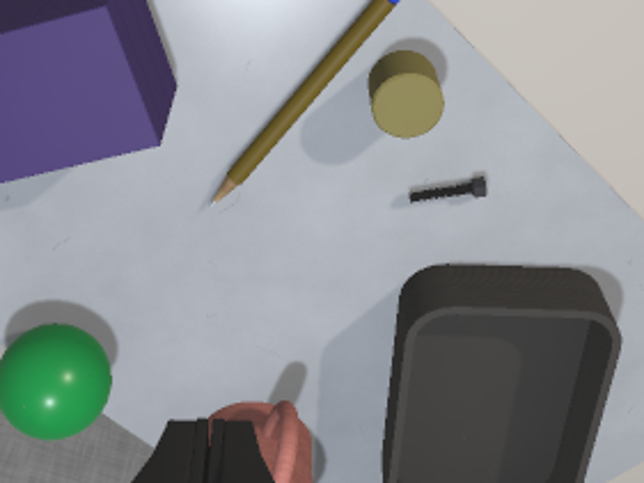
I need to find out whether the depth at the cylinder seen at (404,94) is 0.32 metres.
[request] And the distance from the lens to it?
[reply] The depth is 0.381 metres.
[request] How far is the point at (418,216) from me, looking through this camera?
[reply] About 0.448 metres.
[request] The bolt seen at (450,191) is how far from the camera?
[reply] Around 0.432 metres.
